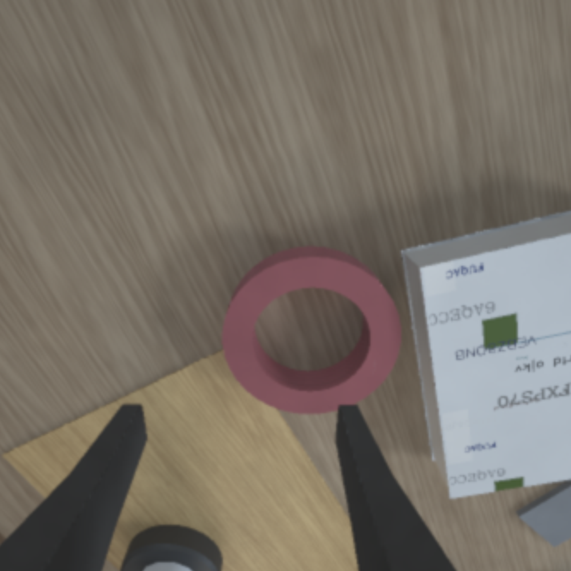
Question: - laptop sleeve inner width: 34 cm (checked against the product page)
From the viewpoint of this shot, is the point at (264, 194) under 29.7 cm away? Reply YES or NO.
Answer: YES.

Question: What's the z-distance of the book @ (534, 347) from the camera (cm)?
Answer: 23.2 cm.

